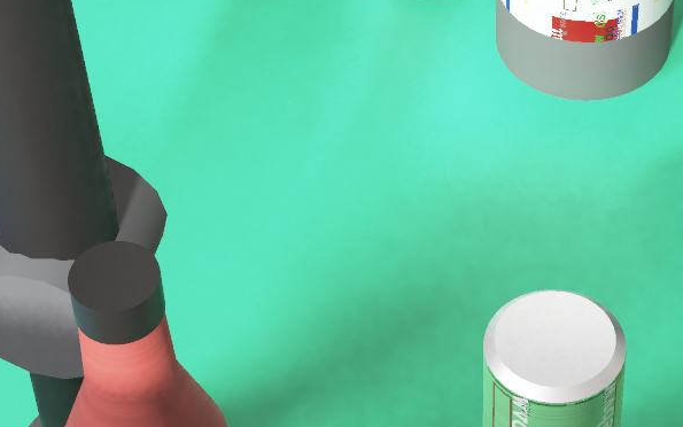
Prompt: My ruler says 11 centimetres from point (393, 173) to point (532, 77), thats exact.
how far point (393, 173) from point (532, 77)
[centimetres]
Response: 11 cm

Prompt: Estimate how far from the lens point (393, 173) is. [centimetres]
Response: 134.4 cm

